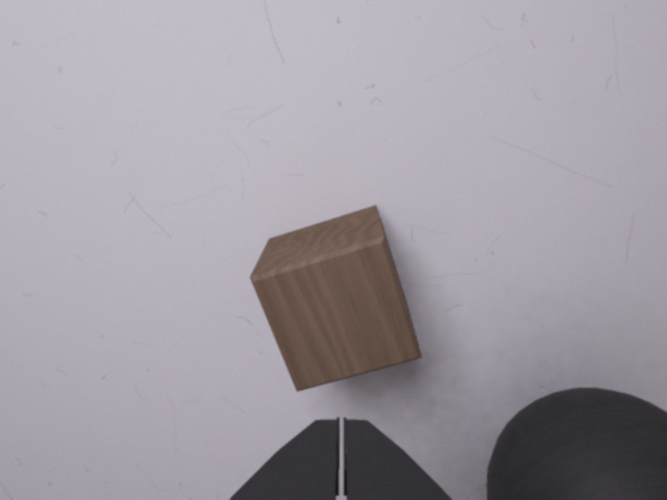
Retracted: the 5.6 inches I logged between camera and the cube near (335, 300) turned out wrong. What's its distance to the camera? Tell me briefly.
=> 5 inches or so.
